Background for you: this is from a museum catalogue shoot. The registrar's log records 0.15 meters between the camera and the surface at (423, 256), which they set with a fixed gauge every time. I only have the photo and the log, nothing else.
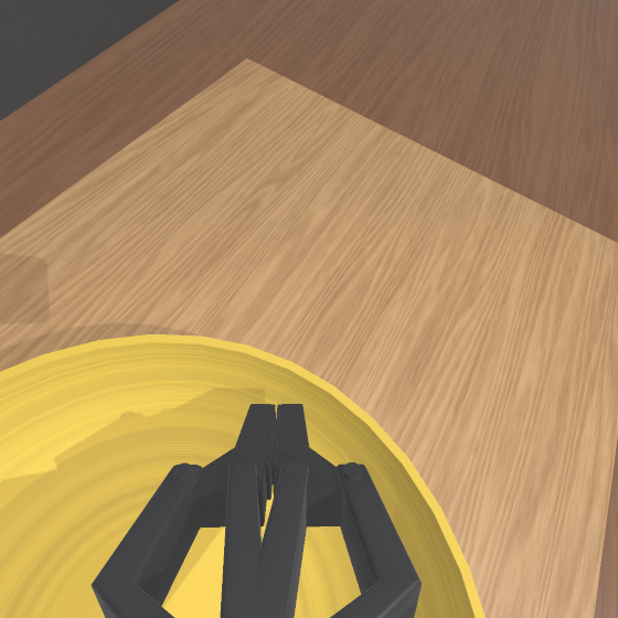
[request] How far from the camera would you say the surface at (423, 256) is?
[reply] 0.15 meters
